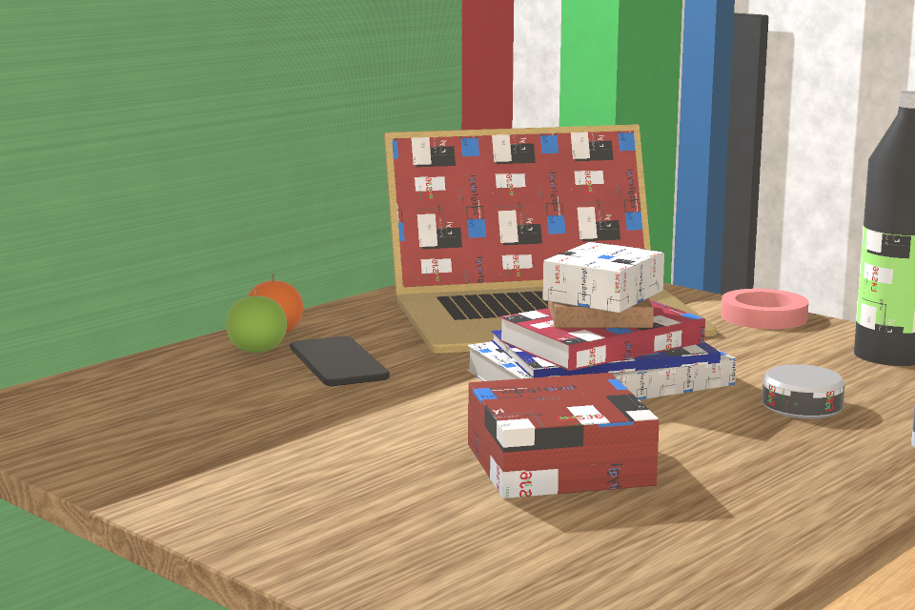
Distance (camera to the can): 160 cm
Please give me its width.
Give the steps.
Distance = 160.0 cm (as stated)
Opposite edges: (763, 389), (844, 393)
Size in the image = sqrt((844 - 763)**2 + (393 - 389)**2) = 81 px
Focal length ~ 1500 px
Physical size = distance * size in the image / focal length = 160.0 * 81 / 1500 = 8.6 cm
